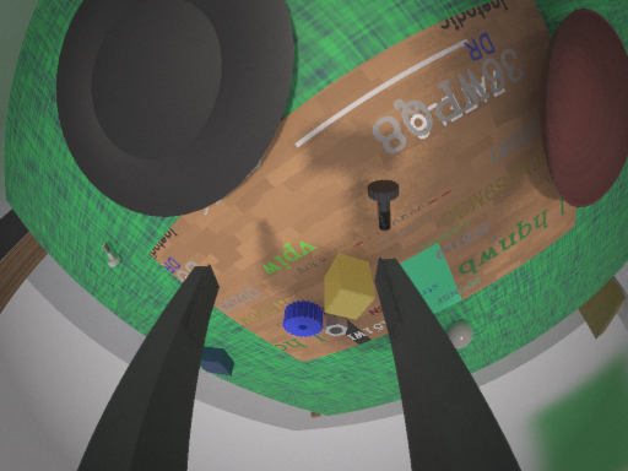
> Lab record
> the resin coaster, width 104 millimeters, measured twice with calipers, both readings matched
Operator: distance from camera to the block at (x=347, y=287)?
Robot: 195 millimeters
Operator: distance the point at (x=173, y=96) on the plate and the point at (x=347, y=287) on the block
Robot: 206 millimeters
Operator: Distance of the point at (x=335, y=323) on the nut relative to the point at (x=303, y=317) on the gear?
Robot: 47 millimeters
